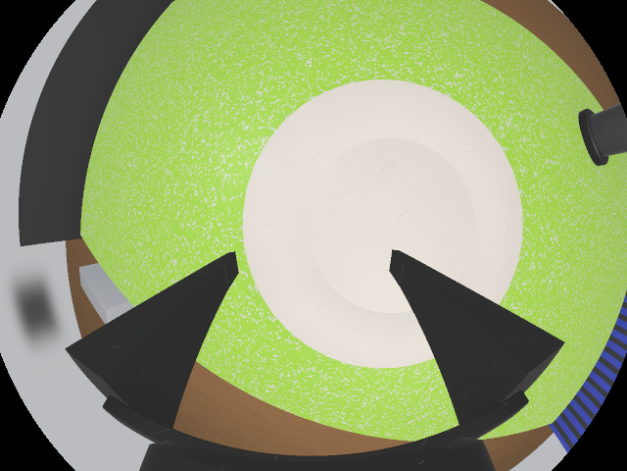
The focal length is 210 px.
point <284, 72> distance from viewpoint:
166 mm
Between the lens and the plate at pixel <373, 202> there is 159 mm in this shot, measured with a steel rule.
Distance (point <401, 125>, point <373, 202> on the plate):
71 mm
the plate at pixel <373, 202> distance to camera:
159 mm
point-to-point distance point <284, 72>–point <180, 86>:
162 mm
